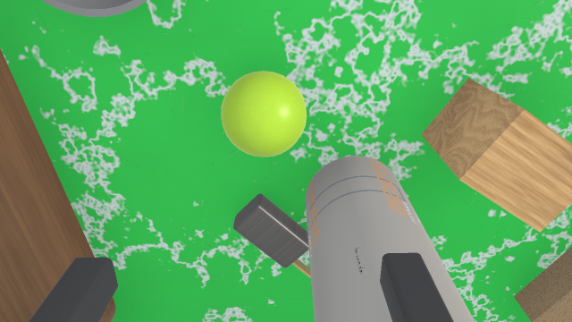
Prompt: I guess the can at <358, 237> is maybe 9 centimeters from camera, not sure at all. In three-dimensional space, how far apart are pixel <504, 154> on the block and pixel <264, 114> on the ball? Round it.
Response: About 10 centimeters, straight-line.

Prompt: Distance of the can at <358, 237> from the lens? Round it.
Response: Roughly 15 centimeters from the viewpoint.

